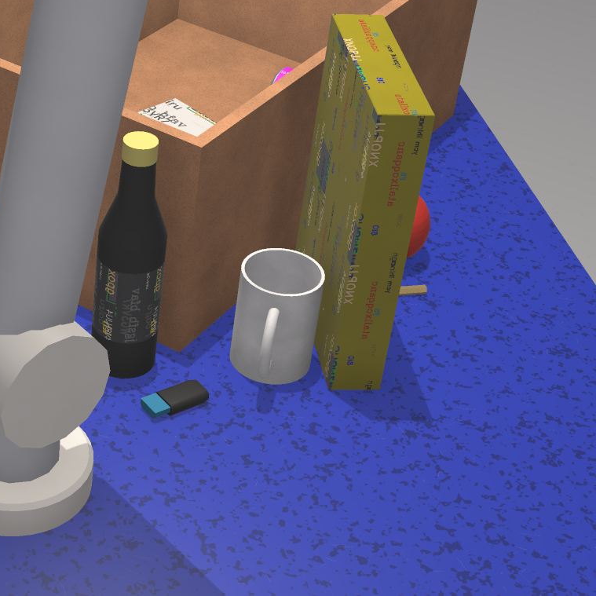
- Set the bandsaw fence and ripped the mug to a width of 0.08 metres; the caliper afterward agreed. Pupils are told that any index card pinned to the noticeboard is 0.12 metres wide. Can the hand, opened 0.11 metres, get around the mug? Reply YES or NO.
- YES
